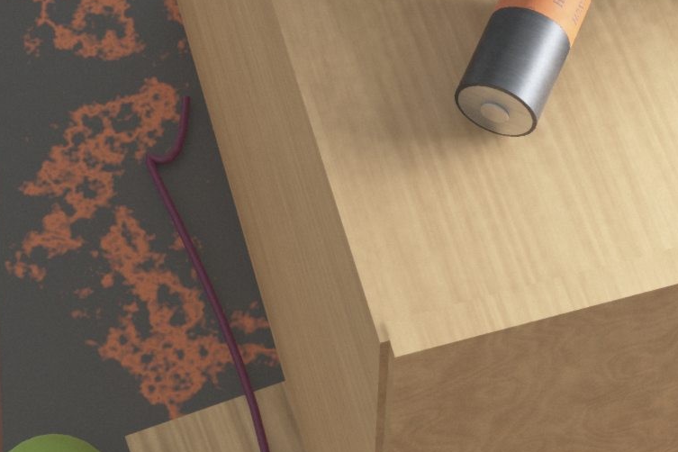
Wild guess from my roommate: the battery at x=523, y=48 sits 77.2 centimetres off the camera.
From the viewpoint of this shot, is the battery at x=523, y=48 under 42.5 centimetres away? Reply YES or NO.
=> NO.
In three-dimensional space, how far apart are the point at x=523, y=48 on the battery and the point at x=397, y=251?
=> 8.9 centimetres.
